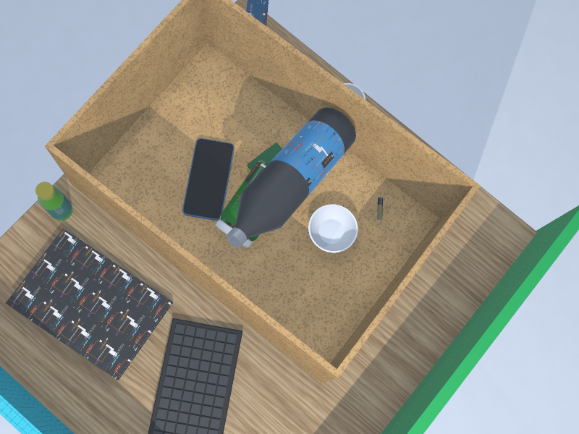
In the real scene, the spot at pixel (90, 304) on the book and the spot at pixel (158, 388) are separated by 0.2 m, point to point.
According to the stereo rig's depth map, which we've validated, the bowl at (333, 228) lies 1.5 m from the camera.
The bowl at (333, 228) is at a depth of 1.5 m.
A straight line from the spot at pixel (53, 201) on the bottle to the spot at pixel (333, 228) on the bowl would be 0.53 m long.
